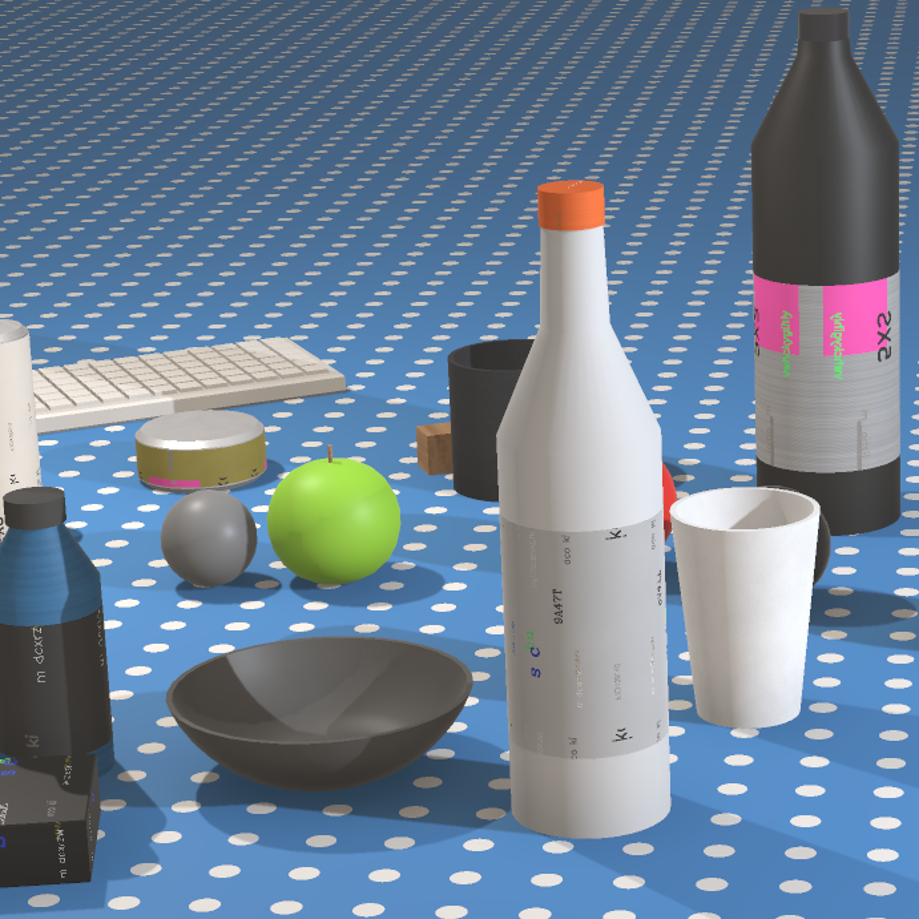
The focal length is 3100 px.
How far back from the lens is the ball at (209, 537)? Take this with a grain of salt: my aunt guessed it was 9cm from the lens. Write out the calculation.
Physical size ≈ 5.5 cm
Endpoints: (161, 537), (256, 537)
Apparent size = 256 - 161 = 95 px
Depth = focal length × physical size / apparent size = 3100 × 5.5 / 95 = 179.5 cm
